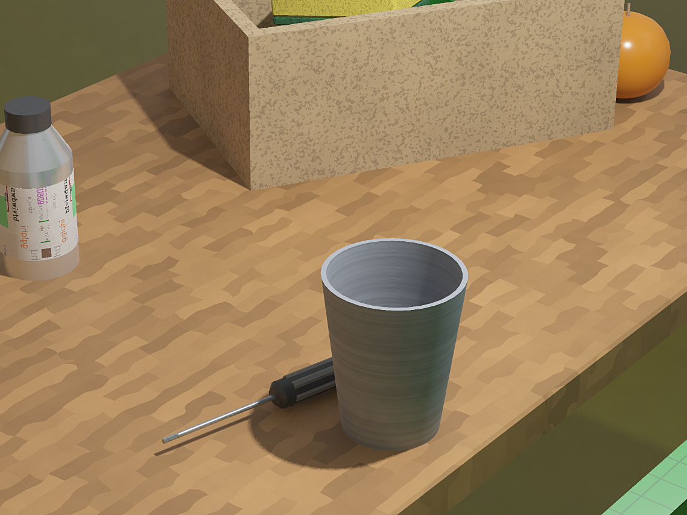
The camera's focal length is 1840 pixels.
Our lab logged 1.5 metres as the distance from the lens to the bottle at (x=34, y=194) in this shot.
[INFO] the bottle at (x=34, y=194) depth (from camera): 1.5 metres
